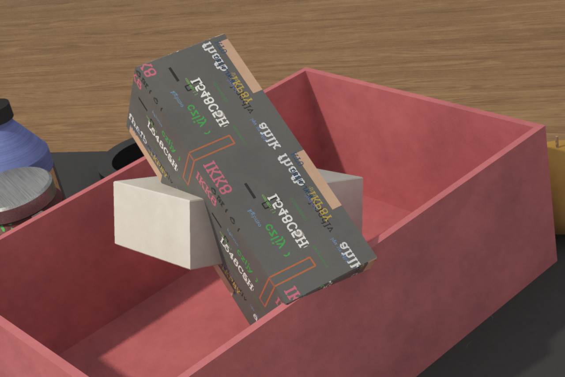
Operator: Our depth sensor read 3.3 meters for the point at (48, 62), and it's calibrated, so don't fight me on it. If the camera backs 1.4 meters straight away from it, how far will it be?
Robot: That would be 4.7 meters.
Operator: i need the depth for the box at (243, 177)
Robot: The camera is 0.685 meters from the box at (243, 177).
